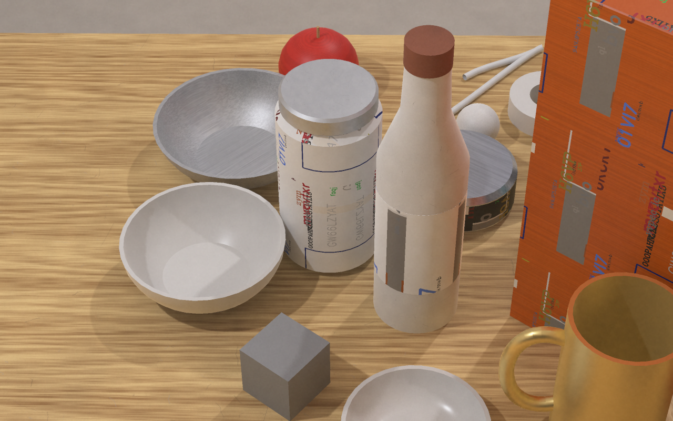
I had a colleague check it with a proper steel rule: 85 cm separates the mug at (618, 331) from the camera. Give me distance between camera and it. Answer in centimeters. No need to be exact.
85 cm
